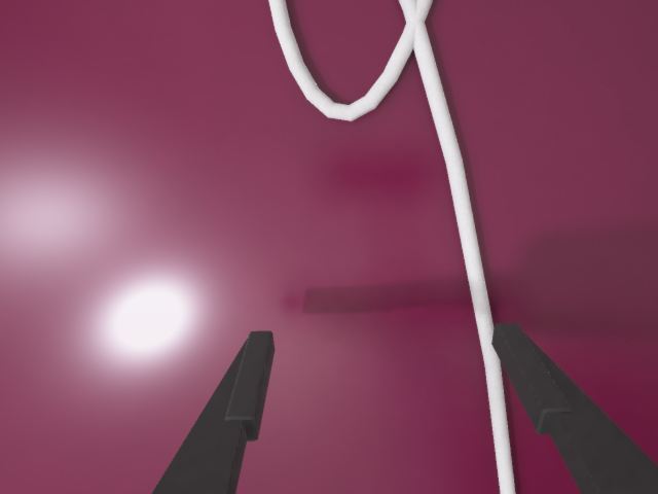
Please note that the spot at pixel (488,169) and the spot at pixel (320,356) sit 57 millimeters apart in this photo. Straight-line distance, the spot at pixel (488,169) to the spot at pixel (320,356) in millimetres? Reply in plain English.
I get 57 millimeters.
